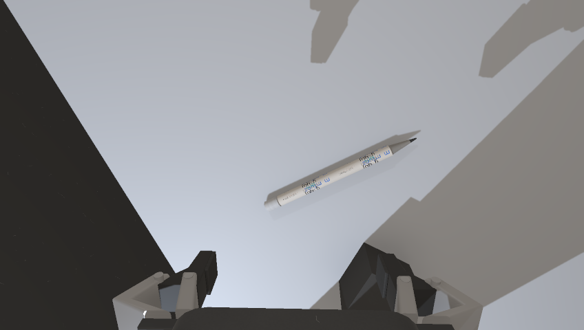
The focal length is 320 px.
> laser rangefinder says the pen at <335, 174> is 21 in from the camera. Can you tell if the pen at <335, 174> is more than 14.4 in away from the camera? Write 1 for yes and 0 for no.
1
